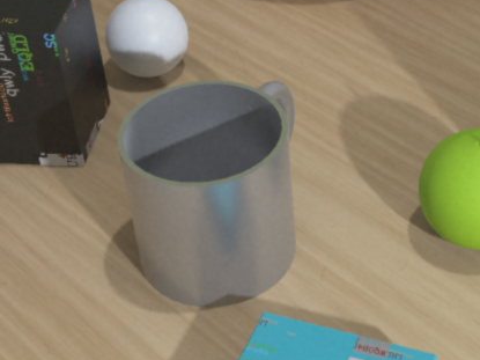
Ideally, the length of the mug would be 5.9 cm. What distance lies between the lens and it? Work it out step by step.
Real span ≈ 11.5 cm
Opposite edges: (205, 81), (207, 306)
Apparent span = √((207 − 205)² + (306 − 81)²) = 225 px
Focal length ≈ 1060 px
Distance = focal length × real span / apparent span = 1060 × 11.5 / 225 = 54.2 cm
